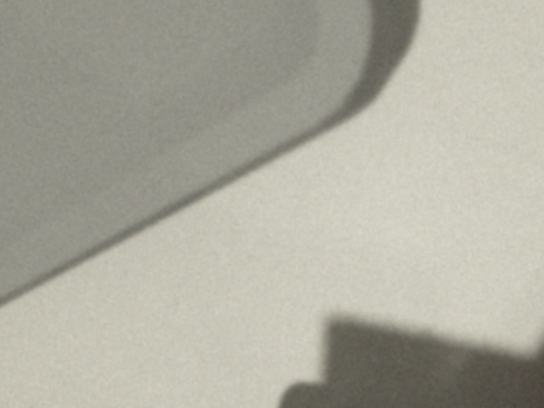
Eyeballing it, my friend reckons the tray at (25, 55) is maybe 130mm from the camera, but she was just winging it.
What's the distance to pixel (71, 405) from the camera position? 122mm
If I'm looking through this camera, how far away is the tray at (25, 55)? 110mm
